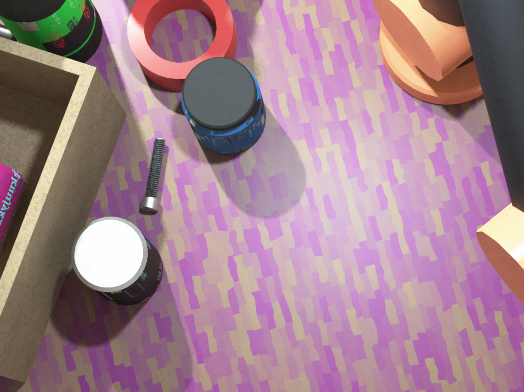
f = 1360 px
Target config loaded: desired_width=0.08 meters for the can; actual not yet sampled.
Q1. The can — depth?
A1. 1.31 meters

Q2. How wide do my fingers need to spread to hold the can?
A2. 0.07 meters

